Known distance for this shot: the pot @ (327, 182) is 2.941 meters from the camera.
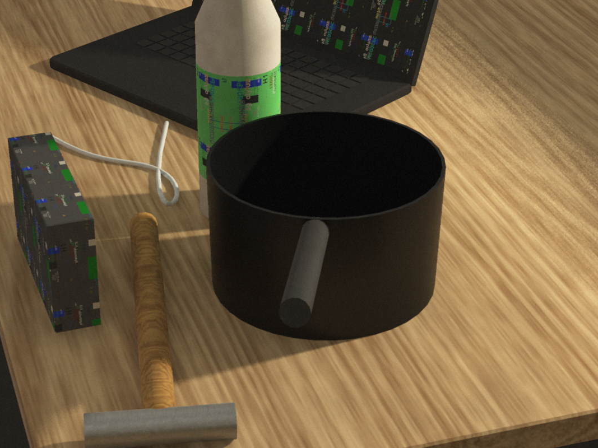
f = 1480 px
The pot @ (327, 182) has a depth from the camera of 2.941 meters.
